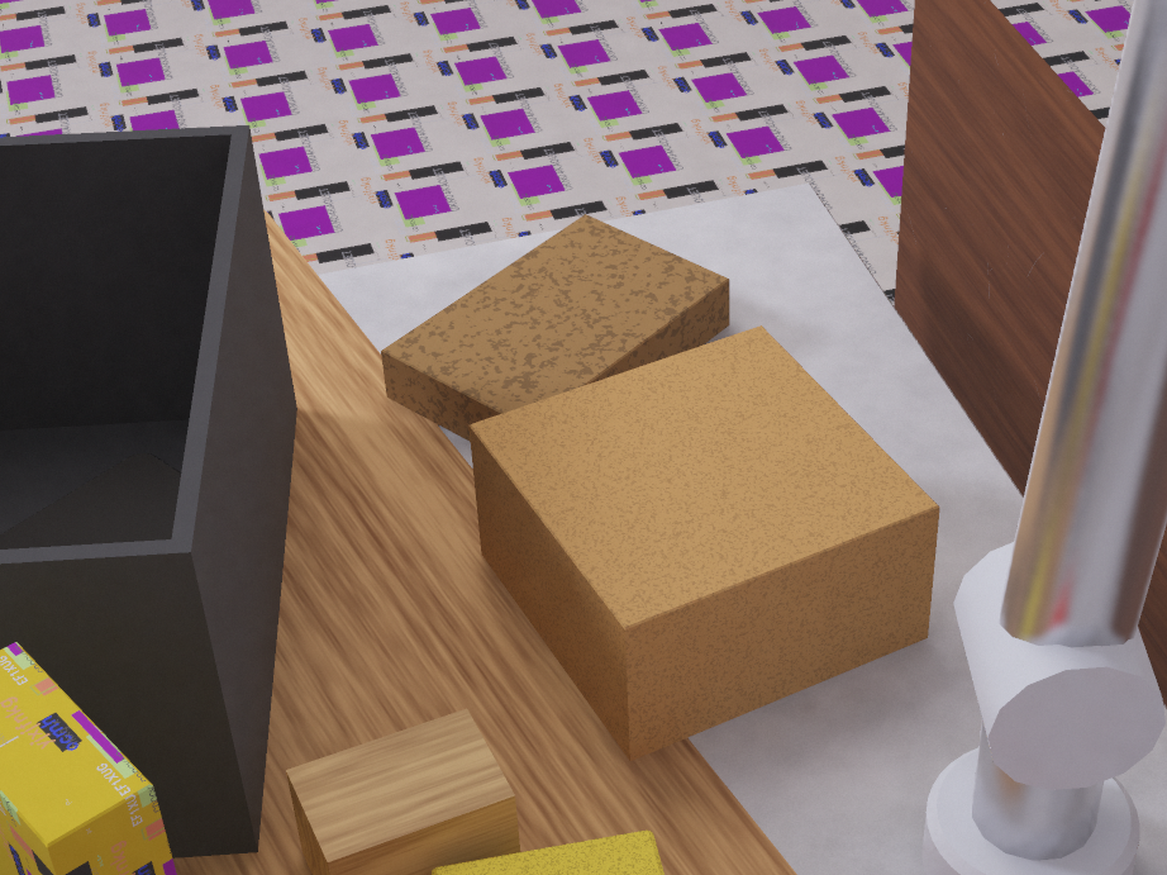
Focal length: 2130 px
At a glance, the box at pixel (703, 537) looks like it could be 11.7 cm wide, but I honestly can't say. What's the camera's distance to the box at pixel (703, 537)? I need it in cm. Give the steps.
Real span ≈ 18.4 cm
Edges: (519, 605), (886, 453)
Span in the image = √((886 - 519)² + (605 - 453)²) = 397 px
Distance from the camera = focal length · real span / span in the image = 2130 · 18.4 / 397 = 98.7 cm
